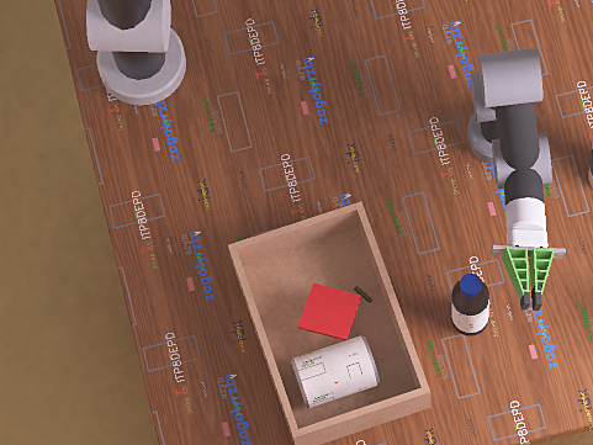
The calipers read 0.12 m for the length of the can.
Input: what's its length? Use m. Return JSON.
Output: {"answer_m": 0.12}
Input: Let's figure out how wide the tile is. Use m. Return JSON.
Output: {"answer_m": 0.08}
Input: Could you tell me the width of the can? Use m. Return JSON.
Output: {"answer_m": 0.08}
